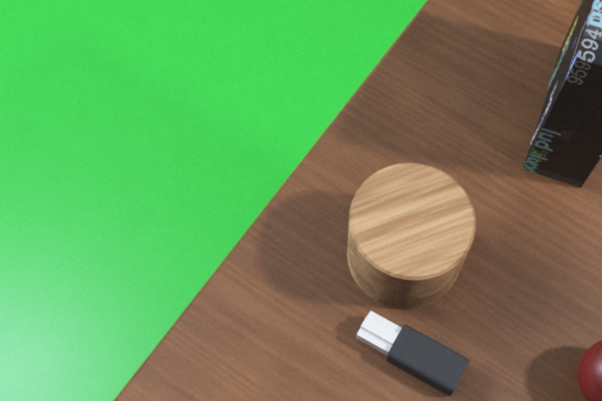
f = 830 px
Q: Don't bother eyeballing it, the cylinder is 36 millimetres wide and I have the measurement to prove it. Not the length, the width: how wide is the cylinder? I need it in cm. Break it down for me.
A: True span = 3.6 cm (your figure)
No estimate is needed, so the answer is 3.6 cm.
